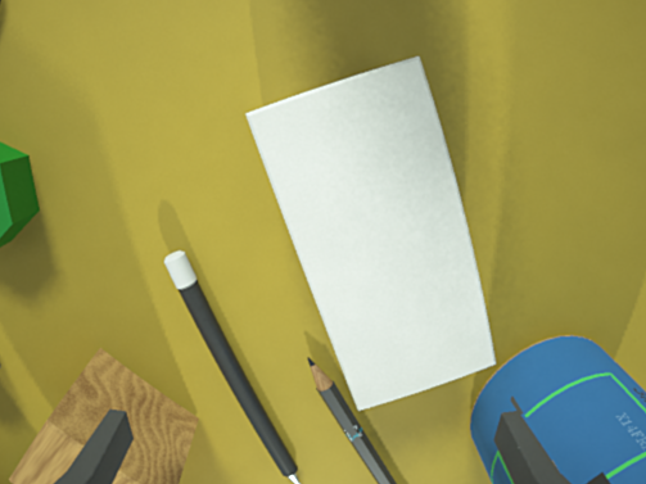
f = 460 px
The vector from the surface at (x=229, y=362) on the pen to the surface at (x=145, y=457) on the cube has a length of 49 mm.
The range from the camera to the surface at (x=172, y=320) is 171 mm.
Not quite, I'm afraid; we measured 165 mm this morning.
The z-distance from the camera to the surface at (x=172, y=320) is 165 mm.
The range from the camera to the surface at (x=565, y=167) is 151 mm.
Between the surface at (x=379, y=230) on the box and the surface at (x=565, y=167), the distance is 90 mm.
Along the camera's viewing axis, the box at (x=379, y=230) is 111 mm out.
